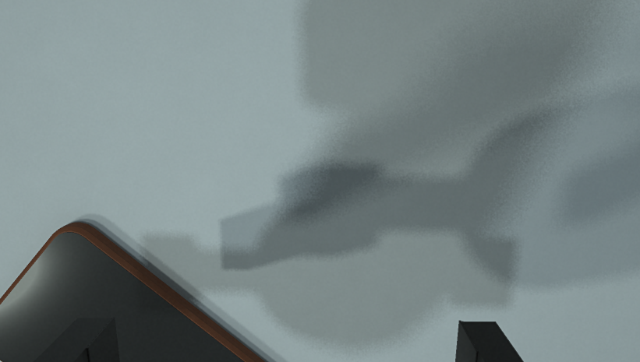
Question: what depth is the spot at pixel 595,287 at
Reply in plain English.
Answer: 19.2 cm from the camera.

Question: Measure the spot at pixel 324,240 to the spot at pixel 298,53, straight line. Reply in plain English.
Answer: ~7.7 cm

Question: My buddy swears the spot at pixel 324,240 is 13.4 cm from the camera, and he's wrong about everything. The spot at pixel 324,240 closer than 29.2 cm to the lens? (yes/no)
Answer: Yes

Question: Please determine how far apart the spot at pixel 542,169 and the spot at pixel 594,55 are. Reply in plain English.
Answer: Estimated: 4.7 cm.

